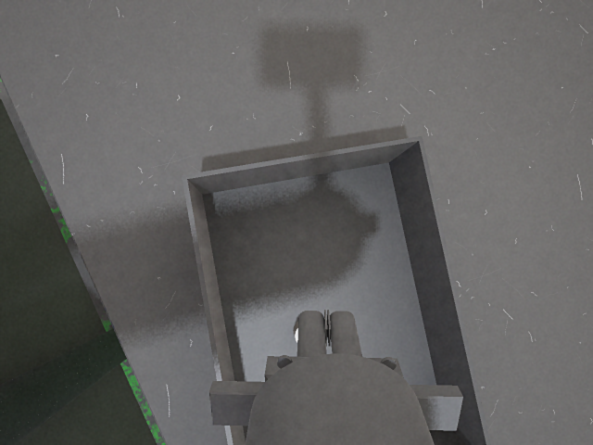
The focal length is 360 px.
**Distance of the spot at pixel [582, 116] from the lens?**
36.7 centimetres.

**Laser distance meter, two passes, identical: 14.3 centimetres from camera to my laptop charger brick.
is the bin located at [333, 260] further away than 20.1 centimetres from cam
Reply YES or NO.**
YES.

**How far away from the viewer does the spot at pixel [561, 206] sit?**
35.5 centimetres.

